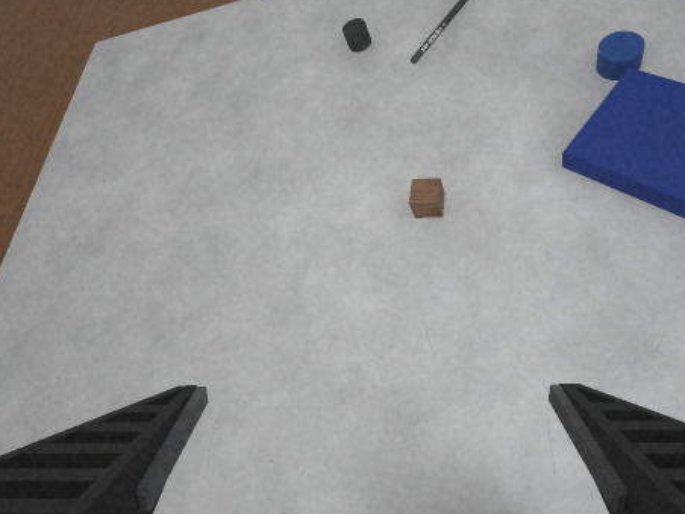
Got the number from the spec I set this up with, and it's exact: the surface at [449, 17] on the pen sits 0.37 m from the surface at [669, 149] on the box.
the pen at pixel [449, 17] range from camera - 0.713 m
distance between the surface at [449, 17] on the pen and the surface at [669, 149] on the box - 0.37 m
